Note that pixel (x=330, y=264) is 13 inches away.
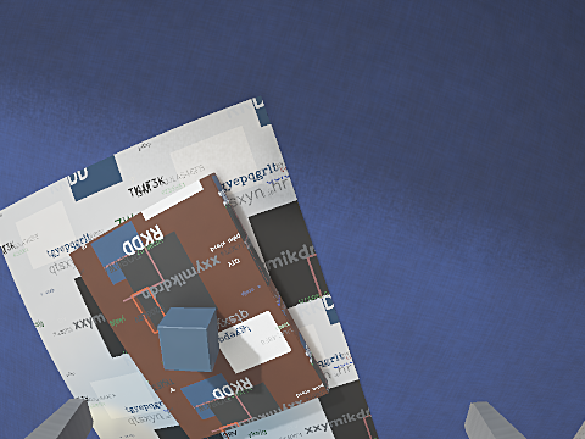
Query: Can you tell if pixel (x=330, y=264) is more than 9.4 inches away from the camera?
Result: Yes
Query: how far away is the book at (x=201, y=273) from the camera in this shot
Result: About 12.2 inches
